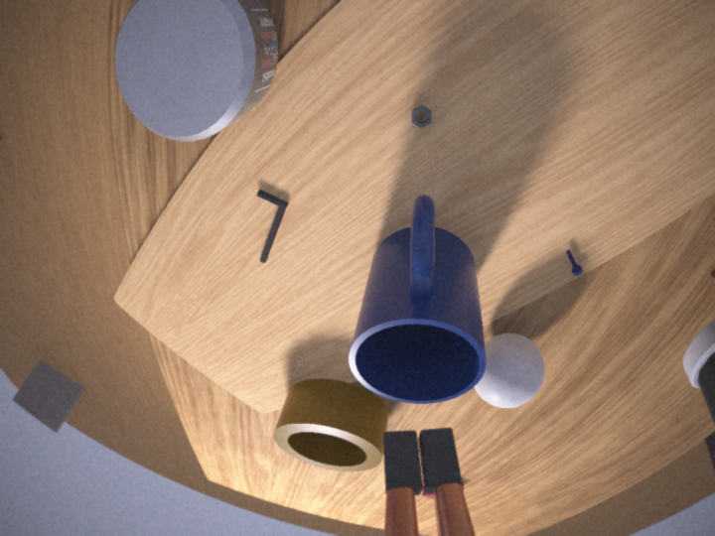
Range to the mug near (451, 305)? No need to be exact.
16 cm
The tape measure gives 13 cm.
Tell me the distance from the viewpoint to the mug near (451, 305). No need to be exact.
13 cm
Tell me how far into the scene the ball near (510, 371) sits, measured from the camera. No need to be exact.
17 cm
